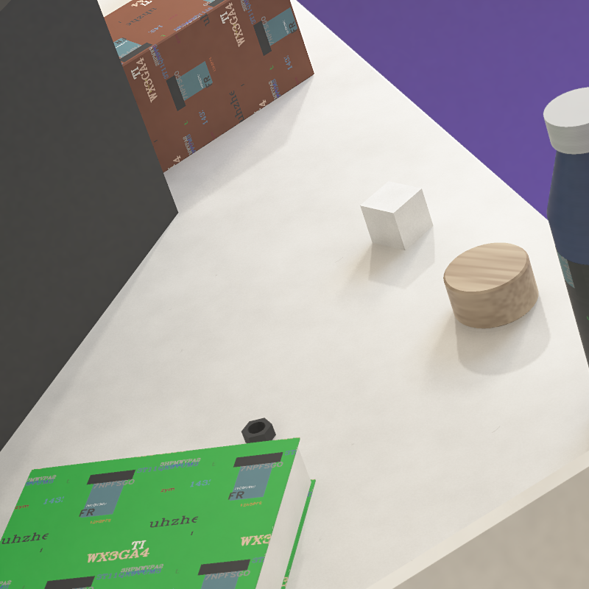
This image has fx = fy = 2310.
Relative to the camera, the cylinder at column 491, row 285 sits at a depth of 1.081 m.
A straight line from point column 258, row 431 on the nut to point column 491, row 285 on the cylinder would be 0.128 m long.
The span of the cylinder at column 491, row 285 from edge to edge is 0.041 m.
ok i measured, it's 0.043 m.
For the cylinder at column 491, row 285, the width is 0.043 m.
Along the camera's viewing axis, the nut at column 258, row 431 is 1.111 m out.
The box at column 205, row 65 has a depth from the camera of 1.352 m.
